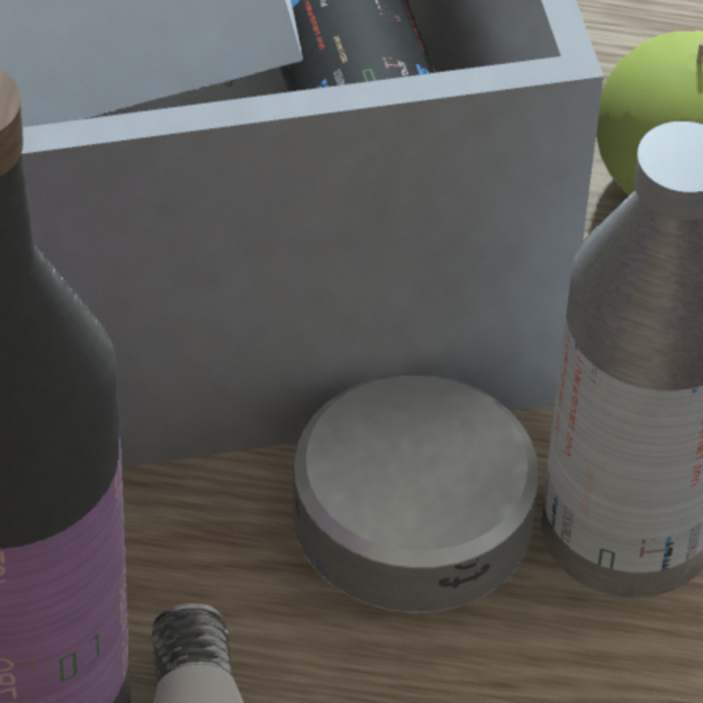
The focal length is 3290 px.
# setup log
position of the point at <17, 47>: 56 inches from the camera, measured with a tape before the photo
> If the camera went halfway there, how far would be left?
28 inches
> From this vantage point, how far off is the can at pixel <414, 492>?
55.4 inches
